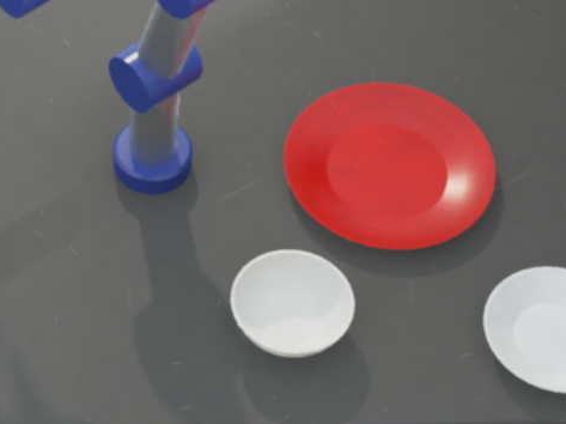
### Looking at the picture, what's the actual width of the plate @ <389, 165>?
0.25 m

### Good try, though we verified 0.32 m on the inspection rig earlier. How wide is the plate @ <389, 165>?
0.32 m

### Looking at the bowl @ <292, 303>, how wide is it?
0.17 m

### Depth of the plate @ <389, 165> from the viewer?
2.63 m

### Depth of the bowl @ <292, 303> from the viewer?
2.48 m

